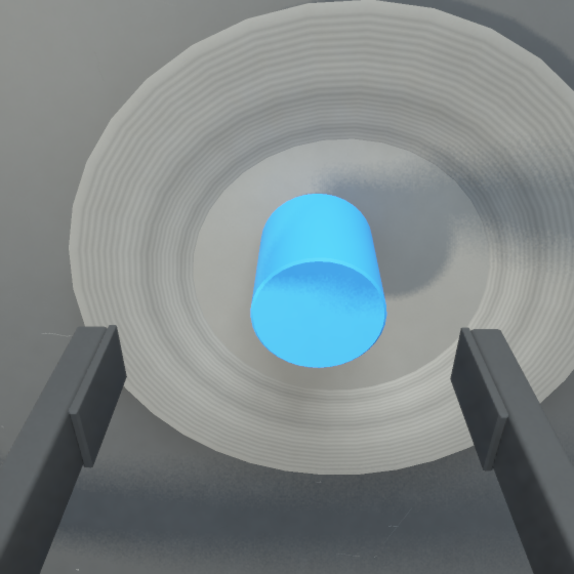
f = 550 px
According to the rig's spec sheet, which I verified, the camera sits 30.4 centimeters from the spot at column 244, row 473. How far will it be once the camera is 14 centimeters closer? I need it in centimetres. 16.4 centimeters.
